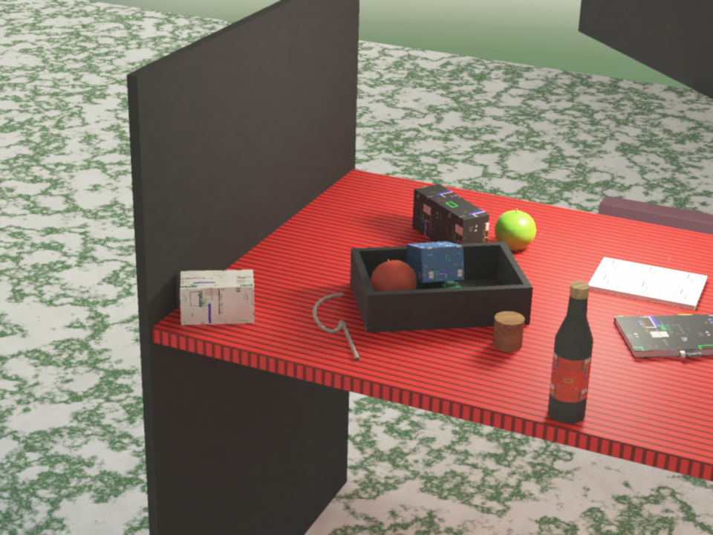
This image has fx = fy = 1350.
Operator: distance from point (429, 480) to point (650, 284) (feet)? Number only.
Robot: 3.7
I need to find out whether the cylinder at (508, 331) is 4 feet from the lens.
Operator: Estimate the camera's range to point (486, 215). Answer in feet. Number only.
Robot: 8.8
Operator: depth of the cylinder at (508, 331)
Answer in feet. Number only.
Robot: 7.7
